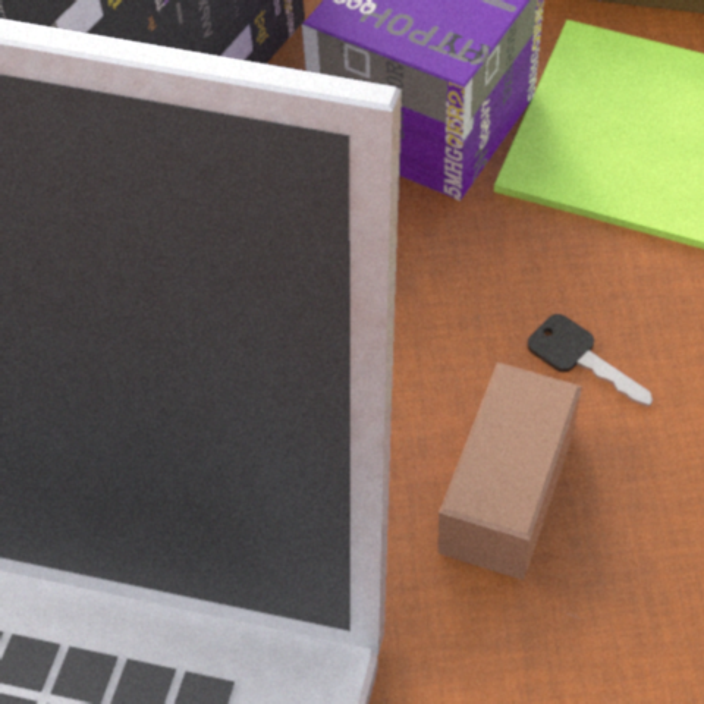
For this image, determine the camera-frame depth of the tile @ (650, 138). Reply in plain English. The tile @ (650, 138) is at a depth of 57.8 centimeters.
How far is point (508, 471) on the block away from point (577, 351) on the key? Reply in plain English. Straight-line distance, point (508, 471) on the block to point (577, 351) on the key: 8 centimeters.
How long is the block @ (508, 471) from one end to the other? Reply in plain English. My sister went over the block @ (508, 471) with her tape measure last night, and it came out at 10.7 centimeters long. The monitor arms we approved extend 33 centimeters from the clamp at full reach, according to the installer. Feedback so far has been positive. The overall length of the block @ (508, 471) works out to 10.7 centimeters.
